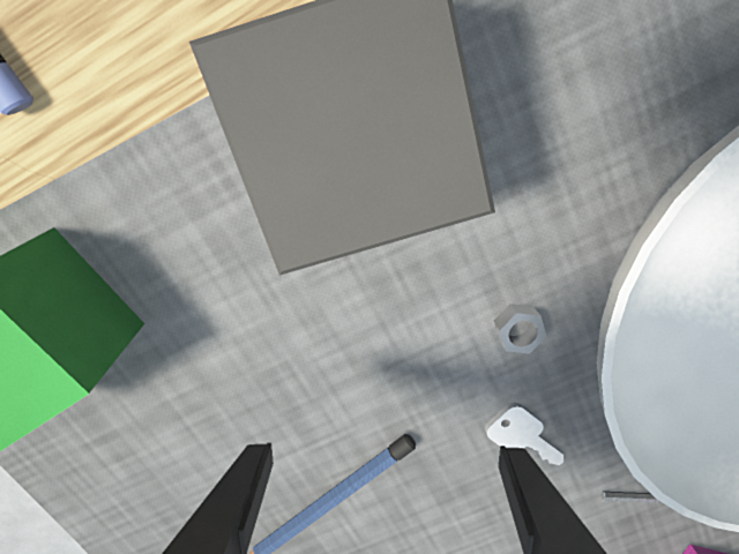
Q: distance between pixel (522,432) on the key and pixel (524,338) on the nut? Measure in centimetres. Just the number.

4.5

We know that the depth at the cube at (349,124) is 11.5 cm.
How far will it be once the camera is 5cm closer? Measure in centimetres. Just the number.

6.5

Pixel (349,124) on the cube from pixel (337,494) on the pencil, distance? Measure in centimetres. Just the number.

16.4

